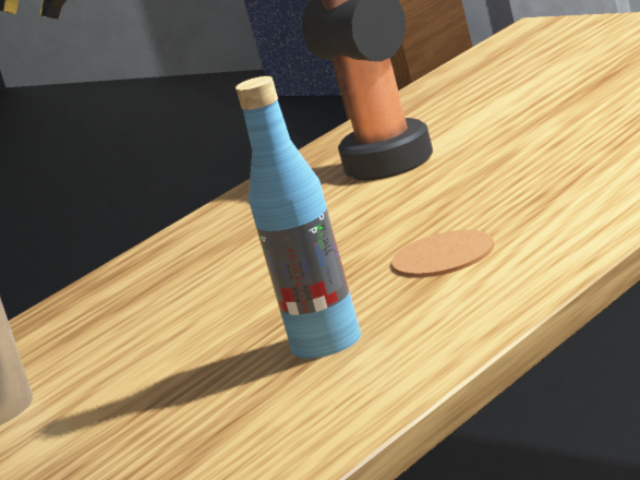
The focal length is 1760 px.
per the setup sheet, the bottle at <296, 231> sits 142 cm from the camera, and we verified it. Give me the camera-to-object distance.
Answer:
142 cm
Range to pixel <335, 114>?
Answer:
465 cm
